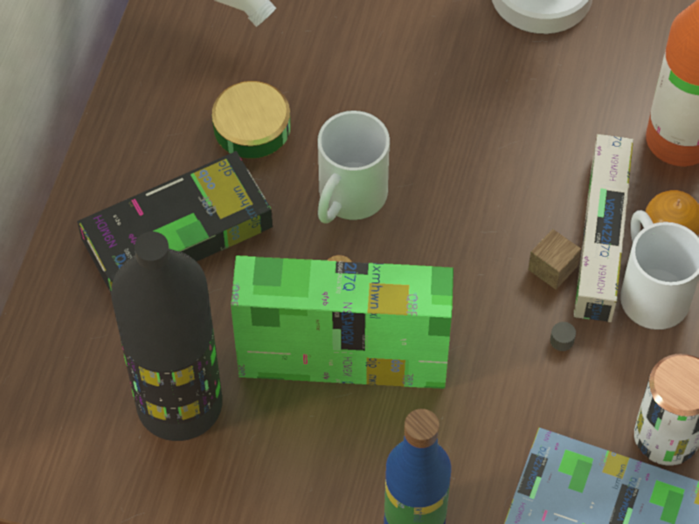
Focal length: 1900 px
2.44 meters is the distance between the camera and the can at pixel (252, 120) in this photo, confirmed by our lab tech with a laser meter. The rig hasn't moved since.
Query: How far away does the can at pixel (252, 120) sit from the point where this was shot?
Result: 2.44 meters.
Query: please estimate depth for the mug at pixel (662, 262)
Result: 2.35 meters.
